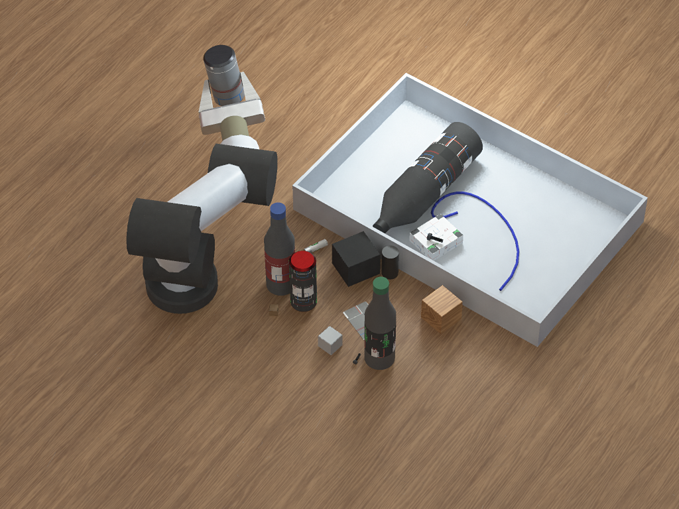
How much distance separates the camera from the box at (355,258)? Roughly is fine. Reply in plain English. 4 m or so.
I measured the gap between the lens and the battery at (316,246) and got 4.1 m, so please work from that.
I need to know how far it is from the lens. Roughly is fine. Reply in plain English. The camera is 4.1 m from the battery at (316,246).
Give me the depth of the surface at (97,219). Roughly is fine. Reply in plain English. That's 4.2 m.
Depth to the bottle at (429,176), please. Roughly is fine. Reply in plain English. The depth is 4.1 m.
